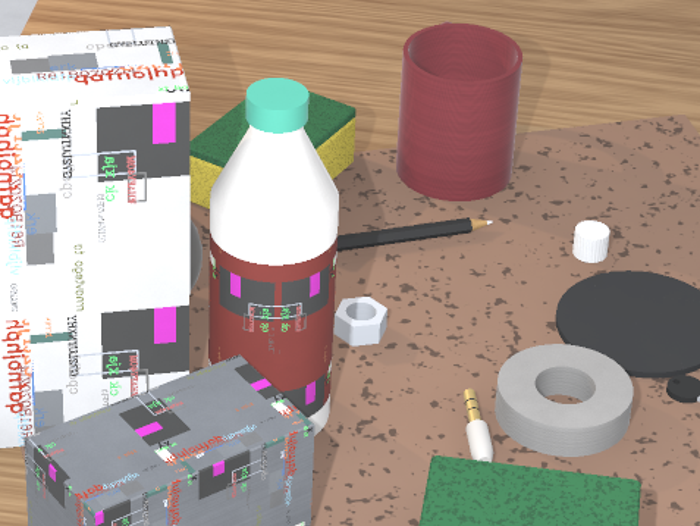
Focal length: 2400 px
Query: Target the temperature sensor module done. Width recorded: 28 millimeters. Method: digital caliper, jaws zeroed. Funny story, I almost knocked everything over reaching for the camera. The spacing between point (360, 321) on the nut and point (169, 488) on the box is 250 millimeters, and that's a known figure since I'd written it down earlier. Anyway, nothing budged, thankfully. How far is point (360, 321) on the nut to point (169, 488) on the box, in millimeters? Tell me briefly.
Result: It comes to 250 millimeters.
